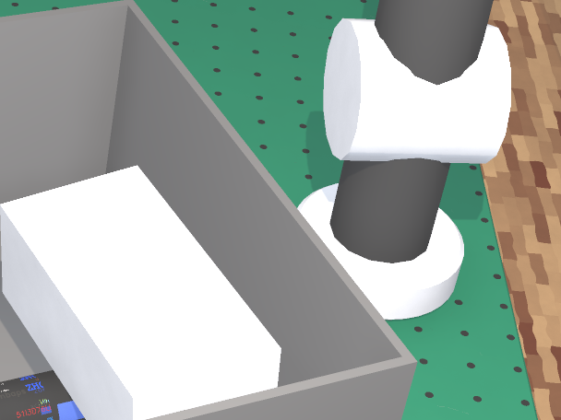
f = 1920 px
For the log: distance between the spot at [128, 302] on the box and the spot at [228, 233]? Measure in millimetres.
roughly 136 millimeters
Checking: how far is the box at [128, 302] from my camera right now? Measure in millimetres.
roughly 1171 millimeters
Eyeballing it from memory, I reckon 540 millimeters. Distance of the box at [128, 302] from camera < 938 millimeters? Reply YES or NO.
NO
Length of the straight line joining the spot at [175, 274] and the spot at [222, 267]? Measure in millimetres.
roughly 113 millimeters
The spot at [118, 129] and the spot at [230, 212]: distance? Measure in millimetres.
roughly 176 millimeters
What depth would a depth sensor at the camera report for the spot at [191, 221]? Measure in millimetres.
roughly 1336 millimeters
